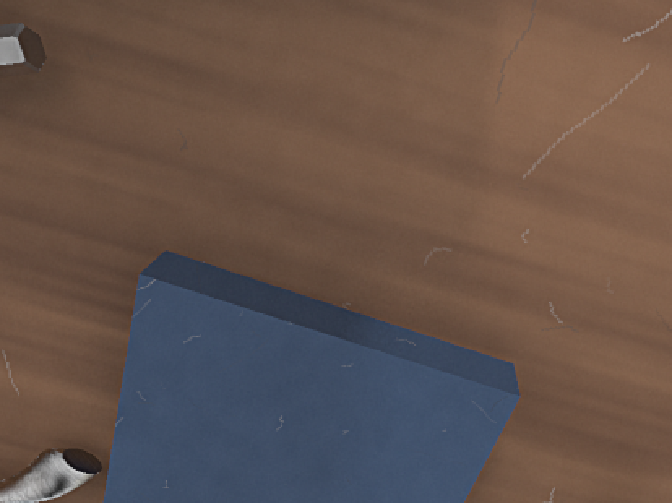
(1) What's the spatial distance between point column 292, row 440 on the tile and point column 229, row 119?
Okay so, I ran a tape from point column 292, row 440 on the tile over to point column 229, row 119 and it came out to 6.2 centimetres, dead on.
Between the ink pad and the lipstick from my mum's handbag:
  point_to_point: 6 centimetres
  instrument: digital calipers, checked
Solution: From what you told me, 6.2 centimetres.
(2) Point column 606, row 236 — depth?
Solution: 10.2 centimetres.
